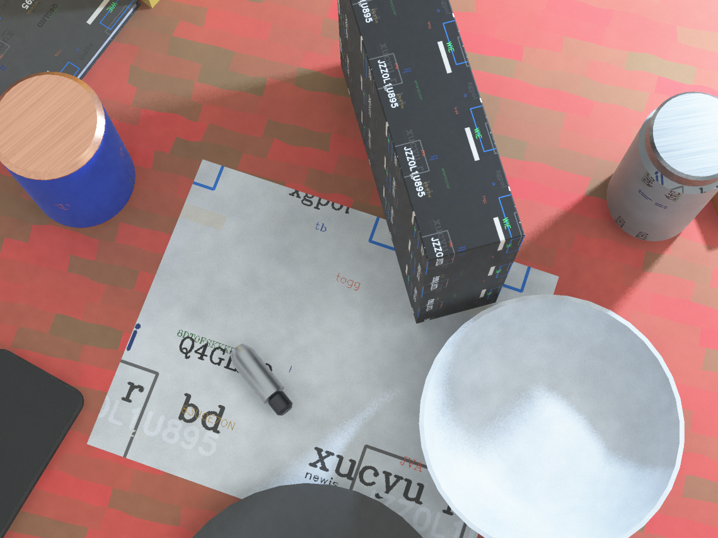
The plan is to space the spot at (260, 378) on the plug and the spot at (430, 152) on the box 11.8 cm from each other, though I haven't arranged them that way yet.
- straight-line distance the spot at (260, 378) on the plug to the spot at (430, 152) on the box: 21 cm
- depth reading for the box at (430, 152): 68.4 cm
